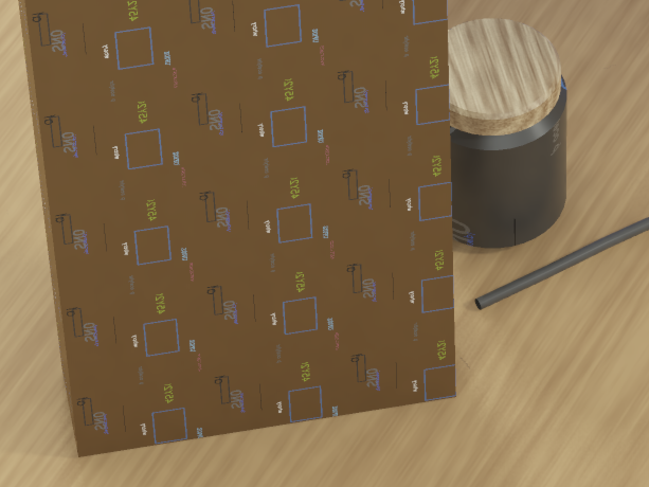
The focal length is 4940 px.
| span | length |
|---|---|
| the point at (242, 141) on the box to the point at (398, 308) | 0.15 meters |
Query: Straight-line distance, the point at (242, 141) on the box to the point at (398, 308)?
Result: 0.15 meters
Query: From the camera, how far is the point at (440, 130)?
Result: About 2.25 meters
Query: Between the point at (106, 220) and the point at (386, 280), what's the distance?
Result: About 0.15 meters
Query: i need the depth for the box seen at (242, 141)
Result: About 2.23 meters
